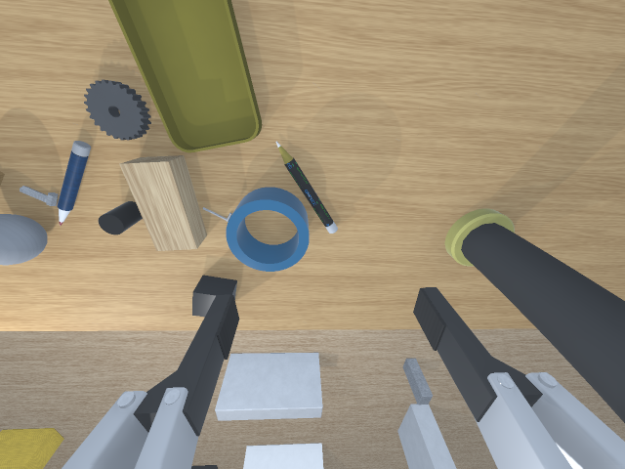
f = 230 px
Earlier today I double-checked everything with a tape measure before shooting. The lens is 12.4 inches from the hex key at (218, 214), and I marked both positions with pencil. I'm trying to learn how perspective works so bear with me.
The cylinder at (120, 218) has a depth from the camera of 10.7 inches.
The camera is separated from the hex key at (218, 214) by 12.4 inches.
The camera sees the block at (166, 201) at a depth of 10.5 inches.
